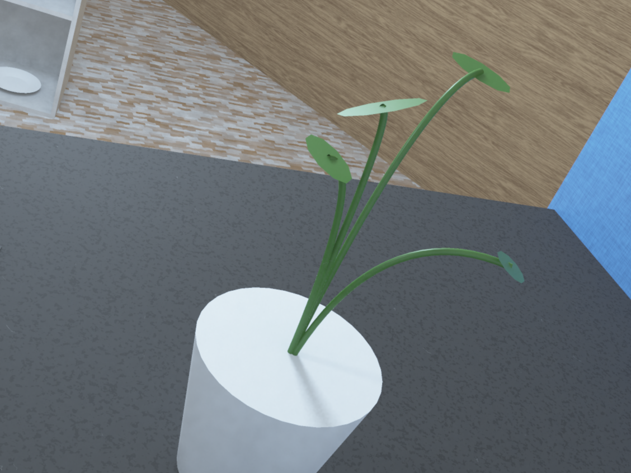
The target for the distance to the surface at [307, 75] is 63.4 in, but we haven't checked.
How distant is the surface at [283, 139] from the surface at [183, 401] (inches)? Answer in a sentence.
Going straight from the surface at [183, 401] to the surface at [283, 139] covers 93.4 in.
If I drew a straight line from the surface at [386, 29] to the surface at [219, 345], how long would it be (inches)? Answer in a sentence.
In the real scene, the surface at [386, 29] and the surface at [219, 345] are separated by 102 in, point to point.
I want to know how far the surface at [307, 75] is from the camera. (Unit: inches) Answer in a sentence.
The distance from the camera to the surface at [307, 75] is 126.7 in.
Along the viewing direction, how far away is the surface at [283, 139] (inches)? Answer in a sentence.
The camera sees the surface at [283, 139] at a depth of 116.2 in.
